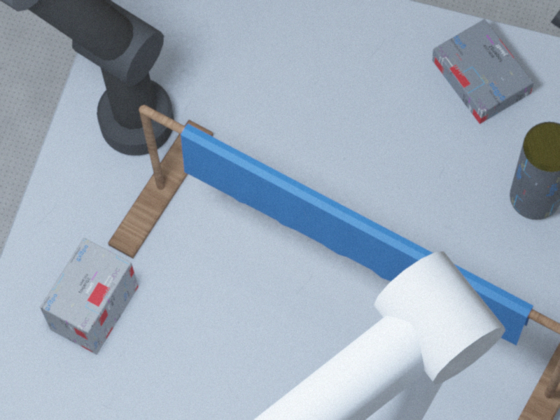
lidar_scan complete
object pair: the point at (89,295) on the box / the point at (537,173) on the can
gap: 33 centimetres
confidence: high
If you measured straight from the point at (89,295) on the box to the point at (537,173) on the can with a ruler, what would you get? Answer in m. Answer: 0.33 meters
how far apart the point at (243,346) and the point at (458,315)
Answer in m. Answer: 0.4 meters
